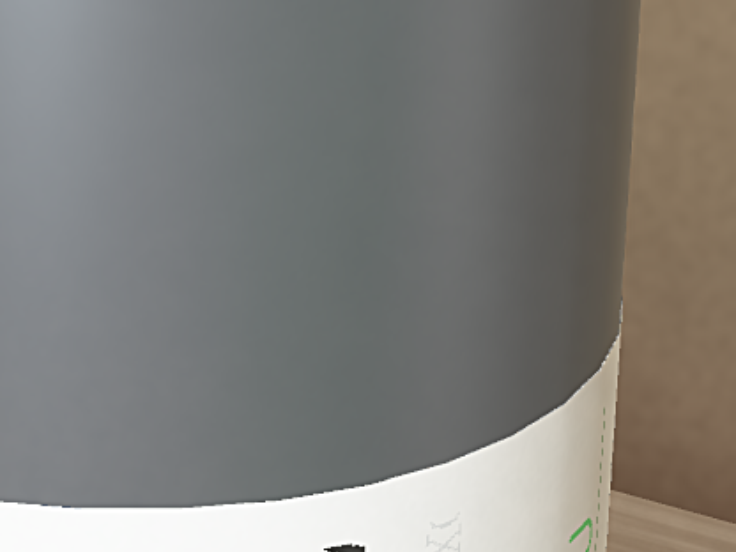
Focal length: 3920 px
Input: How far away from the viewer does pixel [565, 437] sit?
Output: 28.3 cm
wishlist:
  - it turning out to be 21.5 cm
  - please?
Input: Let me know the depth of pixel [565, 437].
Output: 28.3 cm
